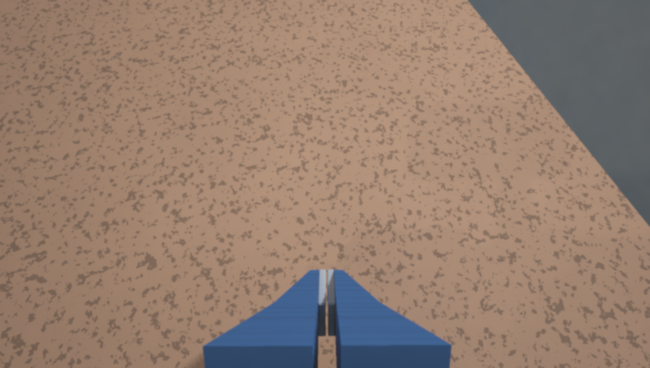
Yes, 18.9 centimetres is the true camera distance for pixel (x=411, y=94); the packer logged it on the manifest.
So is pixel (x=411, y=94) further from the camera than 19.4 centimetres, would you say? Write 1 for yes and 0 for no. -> 0
